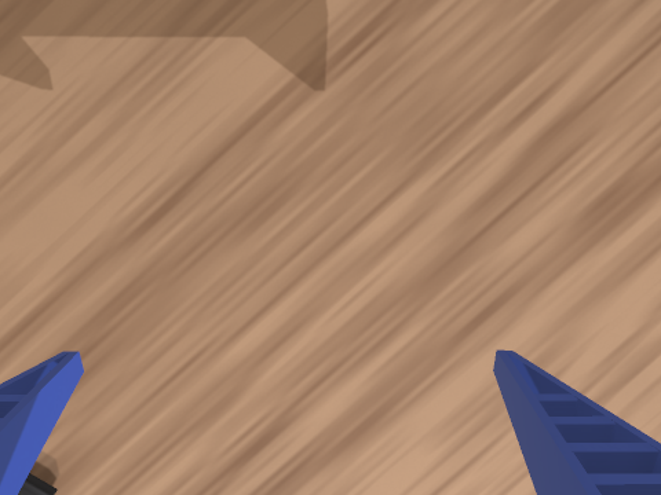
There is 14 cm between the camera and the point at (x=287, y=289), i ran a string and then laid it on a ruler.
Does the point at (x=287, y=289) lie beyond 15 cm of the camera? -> nope
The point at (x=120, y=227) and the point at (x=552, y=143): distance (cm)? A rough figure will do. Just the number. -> 12
